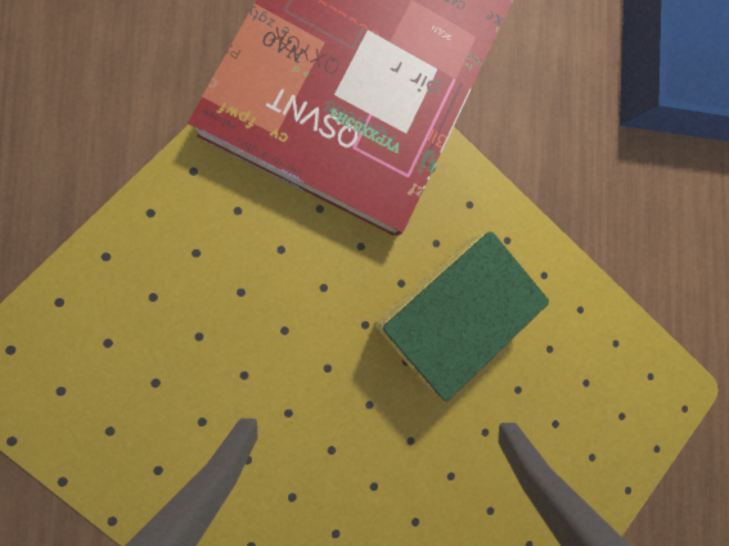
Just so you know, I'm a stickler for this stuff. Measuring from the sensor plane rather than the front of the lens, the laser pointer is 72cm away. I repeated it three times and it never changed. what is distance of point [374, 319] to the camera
Around 30.7cm
